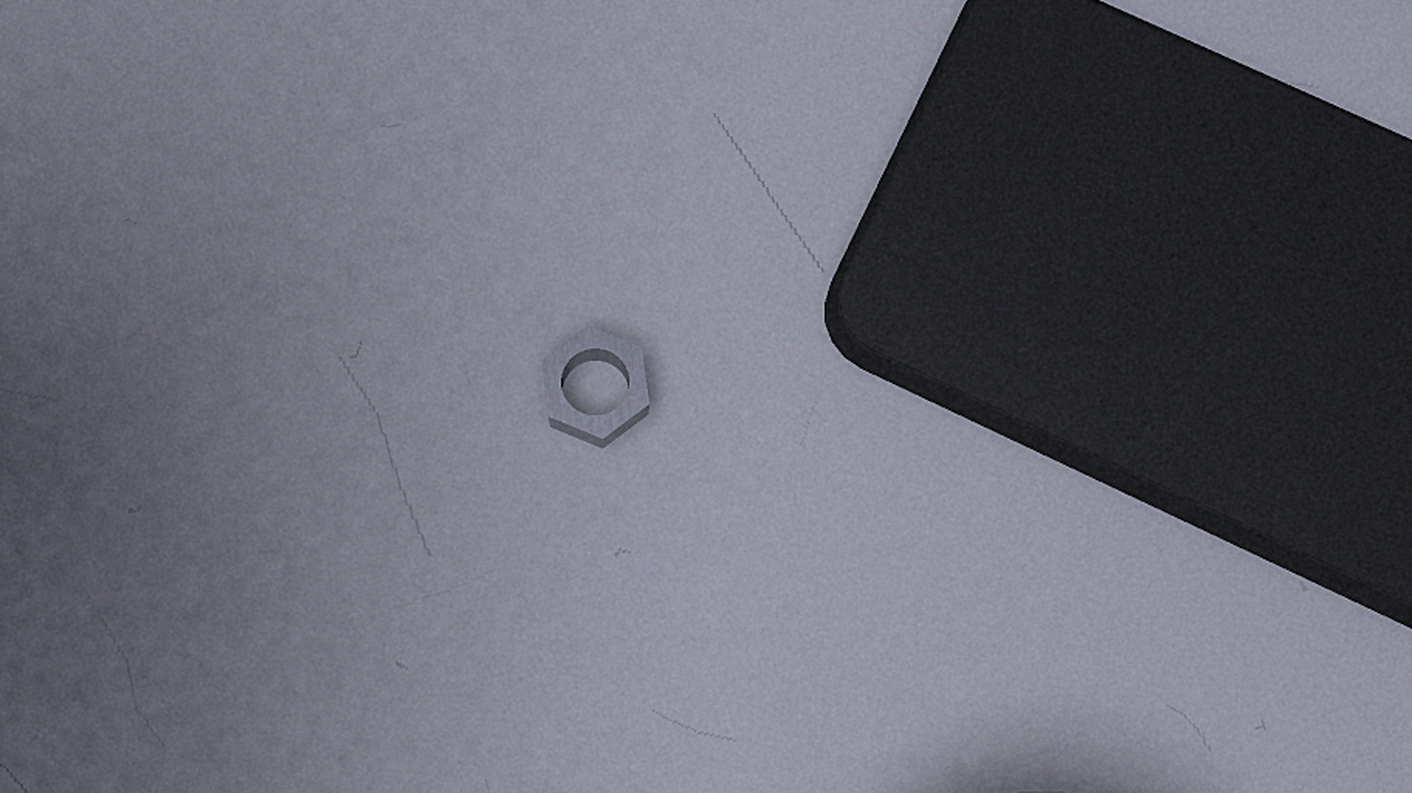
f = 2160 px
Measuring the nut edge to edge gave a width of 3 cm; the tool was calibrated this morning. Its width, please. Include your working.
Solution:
Actual size = 3.0 cm (from the question)
Answer: 3.0 cm
